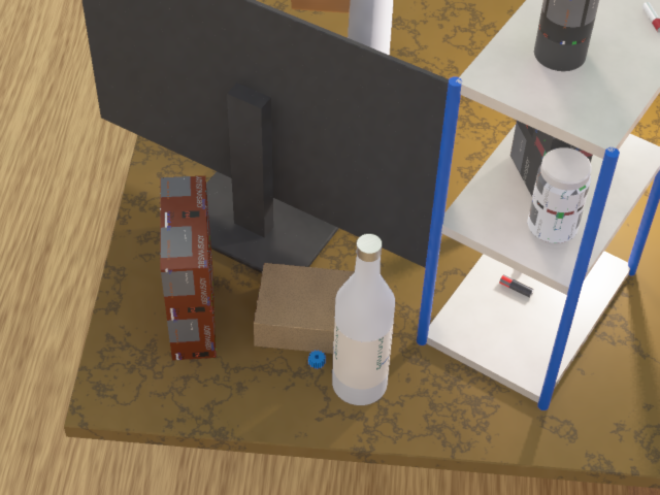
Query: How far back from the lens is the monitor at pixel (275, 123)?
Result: 5.9 ft from the camera.
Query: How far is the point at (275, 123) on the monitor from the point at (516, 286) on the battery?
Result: Around 1.4 ft.
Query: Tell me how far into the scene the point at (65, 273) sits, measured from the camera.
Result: Maybe 10.1 ft.
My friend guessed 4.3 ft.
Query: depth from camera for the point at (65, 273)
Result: Close to 10.1 ft.
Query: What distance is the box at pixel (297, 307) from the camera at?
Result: Depth: 5.9 ft.
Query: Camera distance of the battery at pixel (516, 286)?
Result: Close to 6.2 ft.
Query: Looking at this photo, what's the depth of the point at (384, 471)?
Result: Roughly 9.1 ft from the viewpoint.
